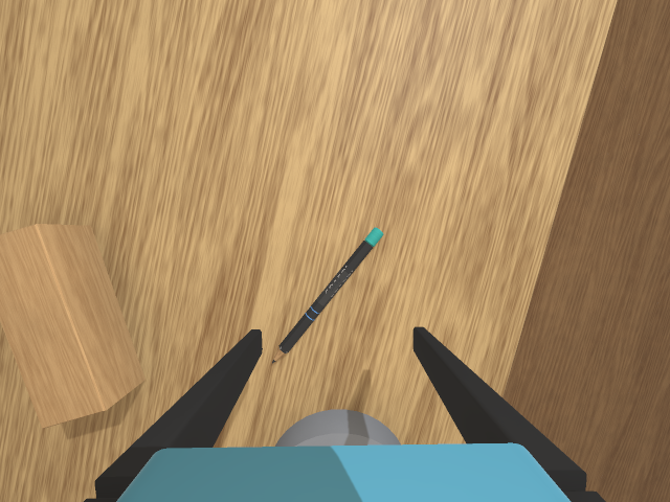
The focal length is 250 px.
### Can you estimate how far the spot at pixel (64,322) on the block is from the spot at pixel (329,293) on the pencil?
0.165 m

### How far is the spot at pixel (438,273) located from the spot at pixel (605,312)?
1.211 m

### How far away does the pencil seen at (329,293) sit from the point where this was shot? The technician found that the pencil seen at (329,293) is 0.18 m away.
0.18 m

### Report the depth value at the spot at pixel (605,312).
0.919 m

